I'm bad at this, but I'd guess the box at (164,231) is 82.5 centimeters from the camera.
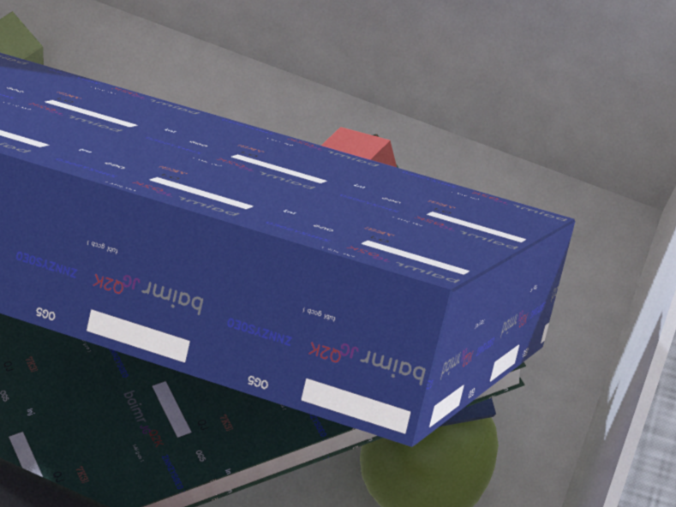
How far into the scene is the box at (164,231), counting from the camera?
The box at (164,231) sits about 82.3 centimeters away.
